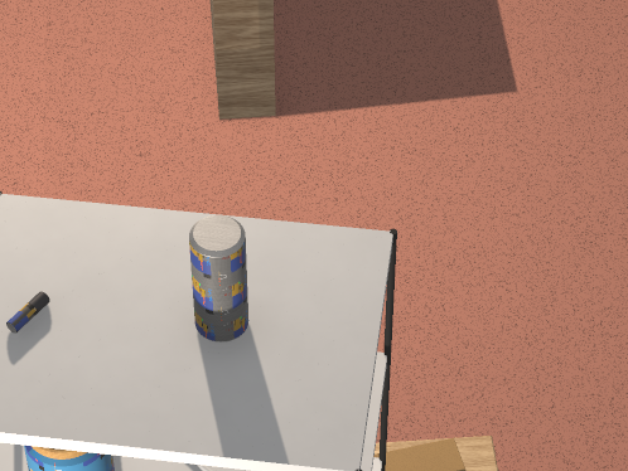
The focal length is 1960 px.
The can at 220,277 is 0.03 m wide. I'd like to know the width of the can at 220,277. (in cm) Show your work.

True size ≈ 3.0 cm (from the question)
Answer: 3.0 cm
